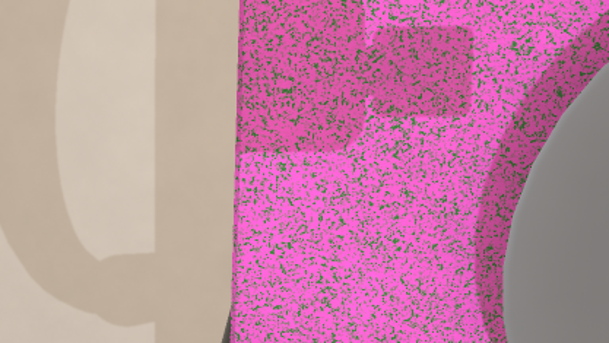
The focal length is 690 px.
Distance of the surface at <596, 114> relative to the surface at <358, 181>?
8.1 centimeters.
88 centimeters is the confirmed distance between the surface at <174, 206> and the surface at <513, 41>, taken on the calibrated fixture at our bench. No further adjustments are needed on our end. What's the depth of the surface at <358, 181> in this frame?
22.6 centimeters.
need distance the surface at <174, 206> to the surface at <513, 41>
88 centimeters.
